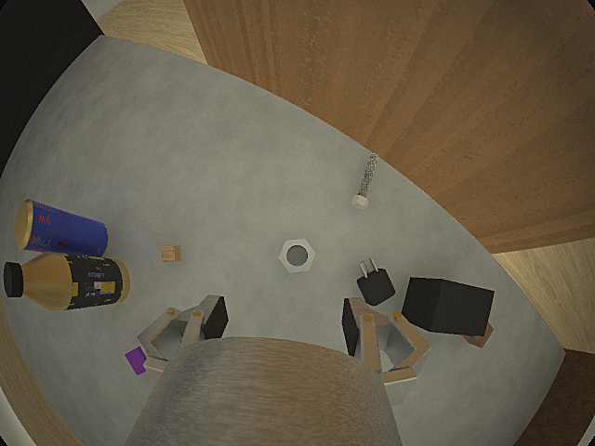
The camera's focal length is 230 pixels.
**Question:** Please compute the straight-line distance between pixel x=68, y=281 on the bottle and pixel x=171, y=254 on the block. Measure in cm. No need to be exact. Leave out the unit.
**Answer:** 12

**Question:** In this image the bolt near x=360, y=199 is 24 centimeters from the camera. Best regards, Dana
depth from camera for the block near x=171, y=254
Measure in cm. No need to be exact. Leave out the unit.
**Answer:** 22

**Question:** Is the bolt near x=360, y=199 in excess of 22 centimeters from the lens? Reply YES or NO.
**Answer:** YES

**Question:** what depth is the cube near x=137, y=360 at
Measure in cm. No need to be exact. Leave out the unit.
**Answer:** 19

